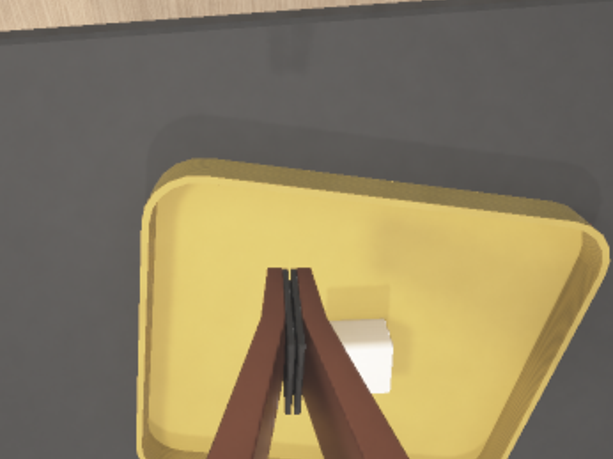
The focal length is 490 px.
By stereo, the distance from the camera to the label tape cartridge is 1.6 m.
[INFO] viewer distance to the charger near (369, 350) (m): 0.22
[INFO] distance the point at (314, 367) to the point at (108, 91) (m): 0.13
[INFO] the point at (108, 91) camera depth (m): 0.18
